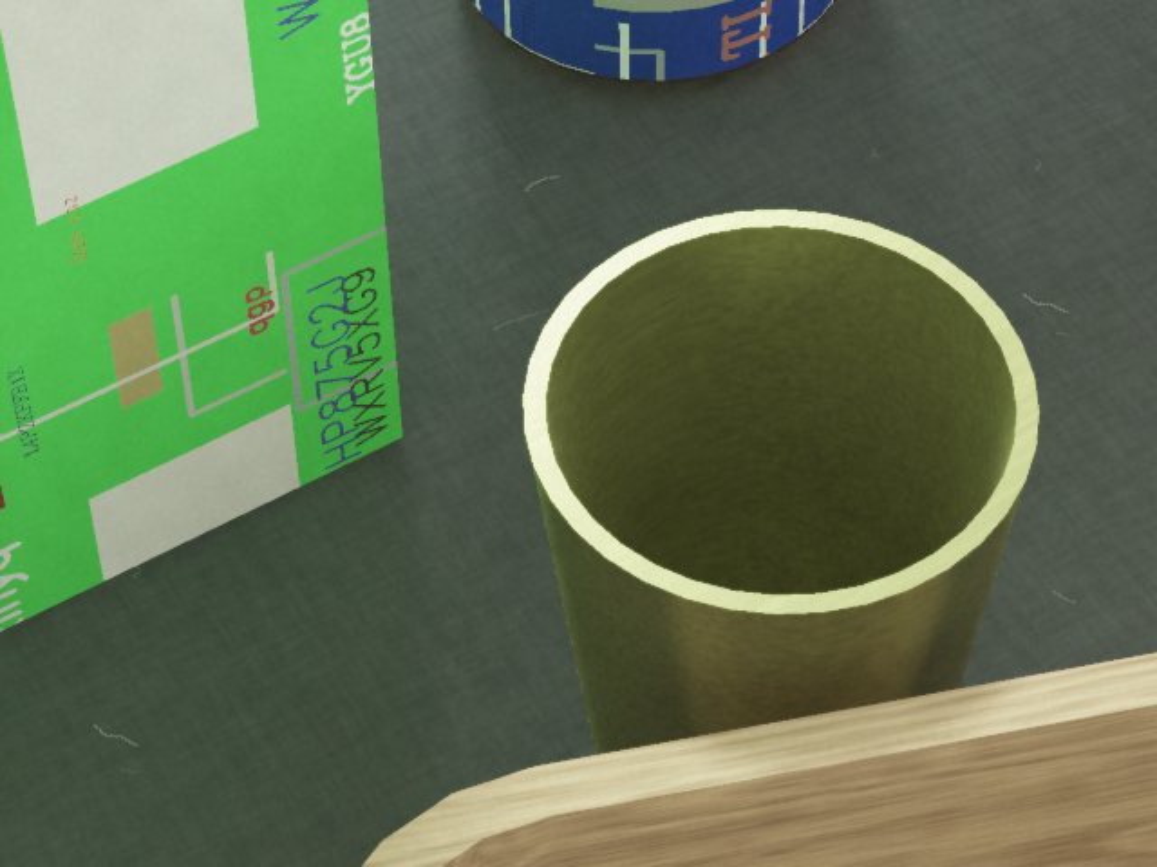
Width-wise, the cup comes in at 6.9 centimeters.
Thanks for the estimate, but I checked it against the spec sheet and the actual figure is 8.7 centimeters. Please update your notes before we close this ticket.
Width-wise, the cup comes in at 8.7 centimeters.
